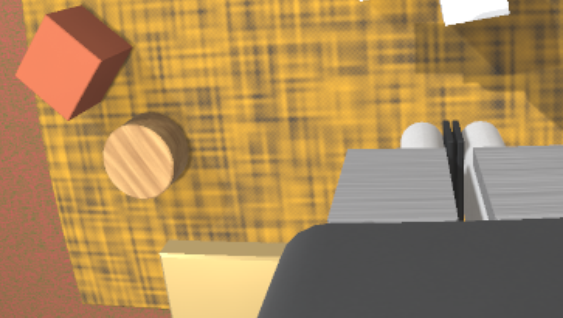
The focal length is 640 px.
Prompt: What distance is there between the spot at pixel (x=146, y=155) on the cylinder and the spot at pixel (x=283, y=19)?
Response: 98 mm.

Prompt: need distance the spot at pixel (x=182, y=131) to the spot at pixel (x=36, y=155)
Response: 1072 mm.

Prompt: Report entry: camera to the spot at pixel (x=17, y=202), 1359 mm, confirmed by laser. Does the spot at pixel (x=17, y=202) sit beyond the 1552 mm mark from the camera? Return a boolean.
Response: False

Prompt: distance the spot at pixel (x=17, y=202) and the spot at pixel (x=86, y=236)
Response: 1087 mm.

